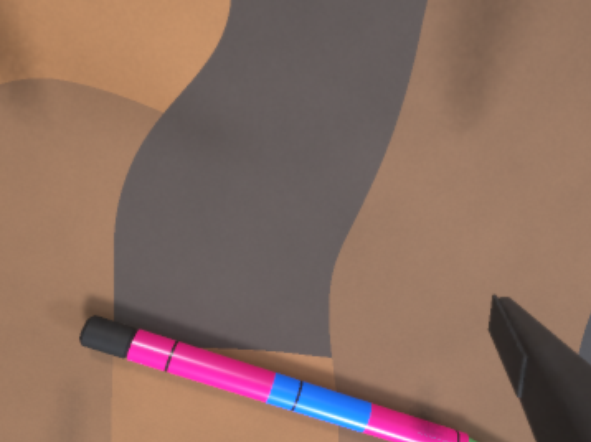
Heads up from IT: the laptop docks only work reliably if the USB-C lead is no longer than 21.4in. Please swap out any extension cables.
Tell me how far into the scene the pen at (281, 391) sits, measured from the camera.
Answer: 5.8in
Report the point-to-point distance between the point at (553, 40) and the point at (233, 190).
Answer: 3in
